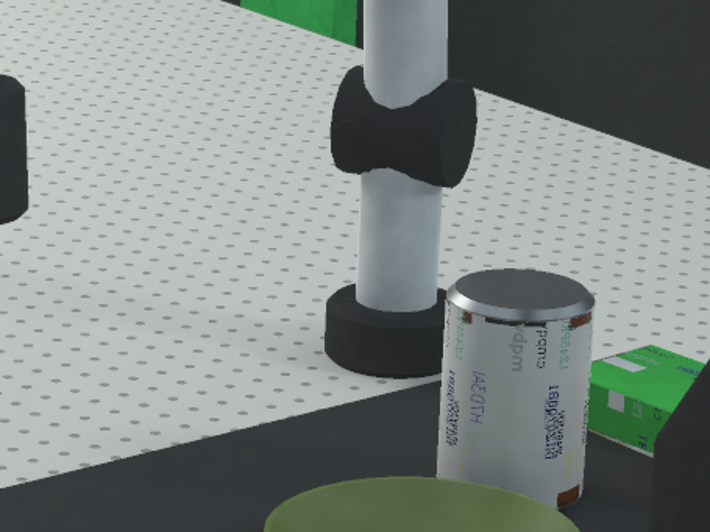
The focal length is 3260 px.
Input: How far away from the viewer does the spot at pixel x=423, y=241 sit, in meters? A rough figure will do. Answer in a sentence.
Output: I'd estimate 1.8m.
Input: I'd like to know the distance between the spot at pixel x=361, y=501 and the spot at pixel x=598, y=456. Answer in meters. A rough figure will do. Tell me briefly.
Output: About 0.2m apart.
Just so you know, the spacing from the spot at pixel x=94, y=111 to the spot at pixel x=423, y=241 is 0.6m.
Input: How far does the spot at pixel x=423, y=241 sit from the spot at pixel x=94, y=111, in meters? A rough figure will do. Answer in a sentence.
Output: I get 0.6m.
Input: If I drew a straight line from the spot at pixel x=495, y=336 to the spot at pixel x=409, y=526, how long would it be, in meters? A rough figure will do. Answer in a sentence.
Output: I get 0.1m.
